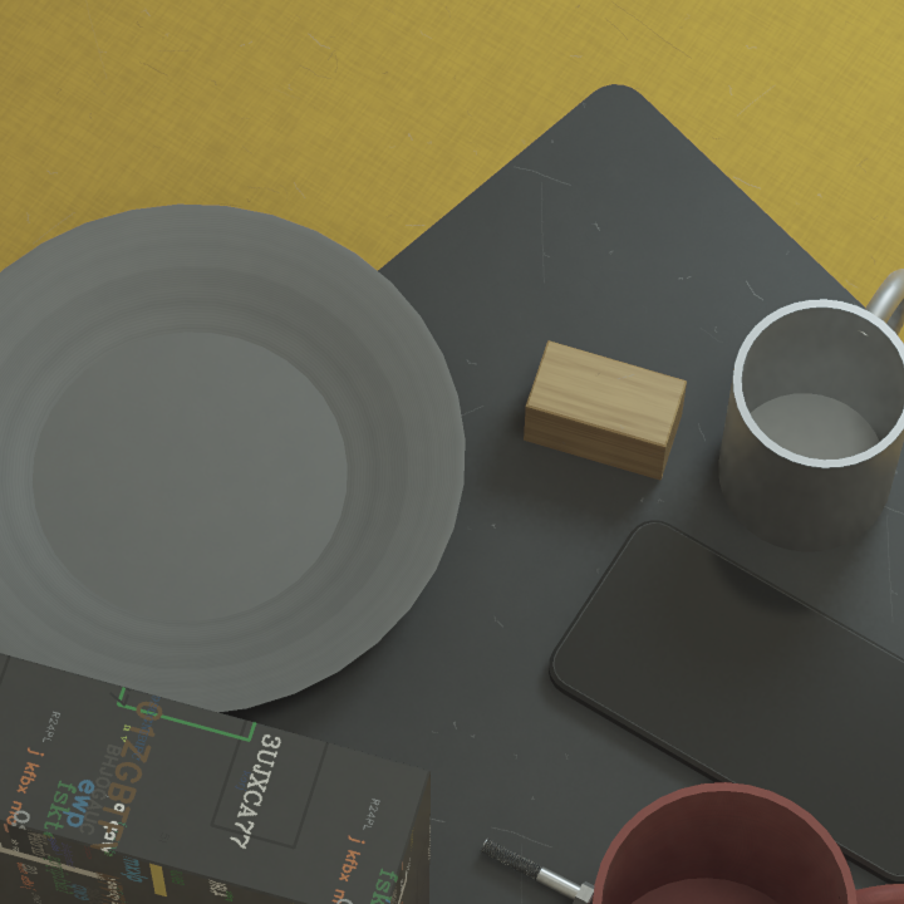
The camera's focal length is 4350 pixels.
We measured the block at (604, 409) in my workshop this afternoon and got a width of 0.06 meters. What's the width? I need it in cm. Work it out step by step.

Physical size ≈ 6.0 cm (given)
There's nothing to calculate: the width is 6.0 cm.
